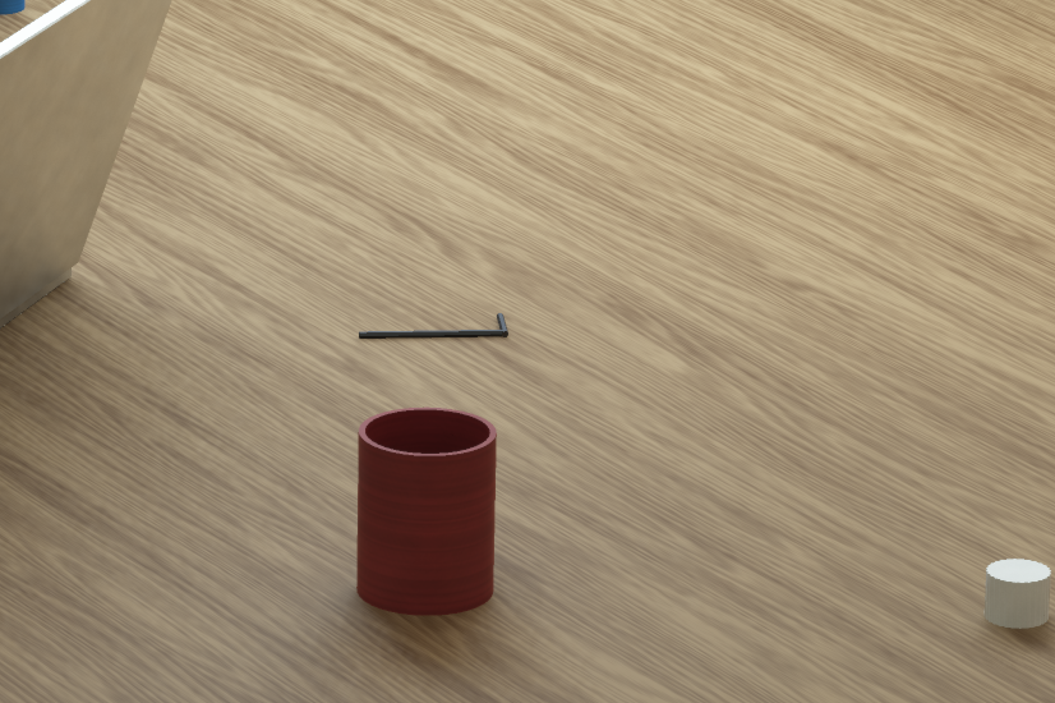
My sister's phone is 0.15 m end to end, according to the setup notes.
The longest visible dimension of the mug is 0.1 m.
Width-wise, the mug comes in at 0.06 m.
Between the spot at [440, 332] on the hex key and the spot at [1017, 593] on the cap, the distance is 0.47 m.
